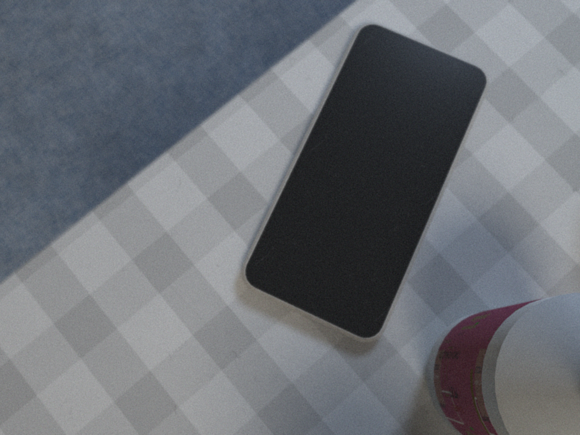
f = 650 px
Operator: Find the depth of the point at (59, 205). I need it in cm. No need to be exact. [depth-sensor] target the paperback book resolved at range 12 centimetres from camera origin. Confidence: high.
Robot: 118 centimetres
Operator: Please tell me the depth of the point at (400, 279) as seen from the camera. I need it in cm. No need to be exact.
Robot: 32 centimetres
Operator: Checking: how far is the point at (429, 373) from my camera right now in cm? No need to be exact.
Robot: 31 centimetres
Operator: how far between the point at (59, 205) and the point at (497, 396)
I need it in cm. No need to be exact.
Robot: 108 centimetres
